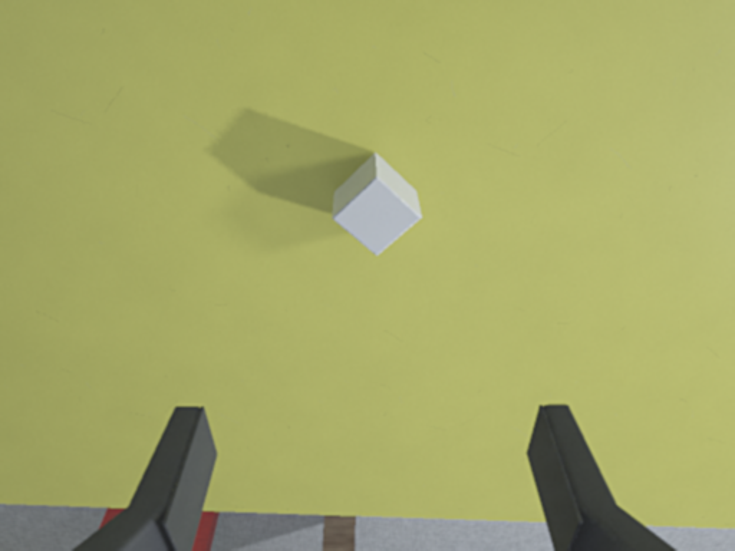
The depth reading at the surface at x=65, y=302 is 27.9 centimeters.
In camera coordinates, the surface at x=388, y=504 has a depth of 38.7 centimeters.
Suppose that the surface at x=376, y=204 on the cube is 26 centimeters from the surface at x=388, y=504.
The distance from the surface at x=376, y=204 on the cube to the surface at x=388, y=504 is 26 centimeters.
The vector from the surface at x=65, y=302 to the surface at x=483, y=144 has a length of 22.8 centimeters.
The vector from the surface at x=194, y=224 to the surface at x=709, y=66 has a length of 23.5 centimeters.
